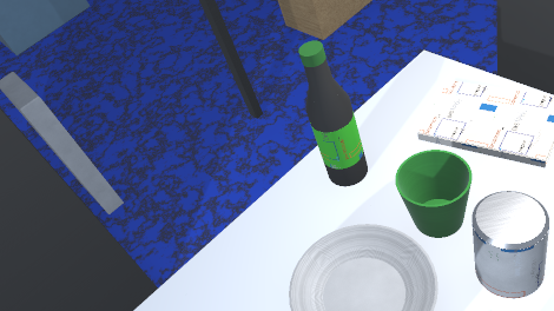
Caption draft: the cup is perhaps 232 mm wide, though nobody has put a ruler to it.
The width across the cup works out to 87 mm.
